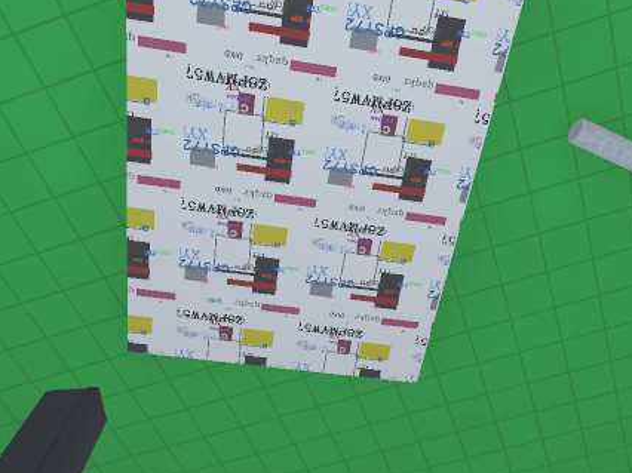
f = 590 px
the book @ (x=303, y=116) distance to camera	24 cm
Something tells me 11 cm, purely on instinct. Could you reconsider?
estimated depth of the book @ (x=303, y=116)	24 cm
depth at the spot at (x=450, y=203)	26 cm
